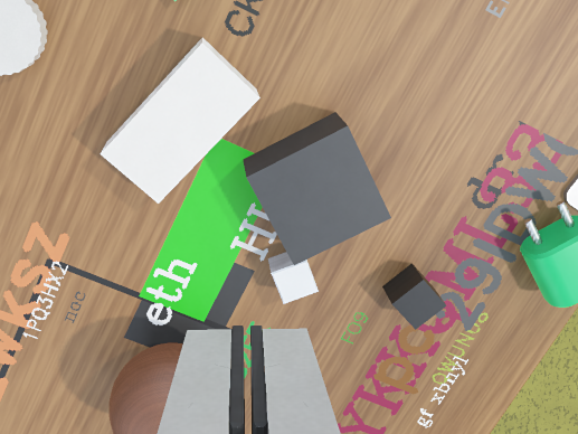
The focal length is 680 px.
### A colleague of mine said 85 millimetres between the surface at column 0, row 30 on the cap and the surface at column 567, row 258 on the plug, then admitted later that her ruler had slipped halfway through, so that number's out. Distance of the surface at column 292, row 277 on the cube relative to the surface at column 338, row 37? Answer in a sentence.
As the crow flies, the surface at column 292, row 277 on the cube to the surface at column 338, row 37 is 127 millimetres.

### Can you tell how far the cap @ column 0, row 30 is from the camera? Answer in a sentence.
In camera coordinates, the cap @ column 0, row 30 has a depth of 309 millimetres.

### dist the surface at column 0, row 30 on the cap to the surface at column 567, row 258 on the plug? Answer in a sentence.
A string stretched from the surface at column 0, row 30 on the cap to the surface at column 567, row 258 on the plug would measure 309 millimetres.

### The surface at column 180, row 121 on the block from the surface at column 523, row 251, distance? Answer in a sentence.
A string stretched from the surface at column 180, row 121 on the block to the surface at column 523, row 251 would measure 201 millimetres.

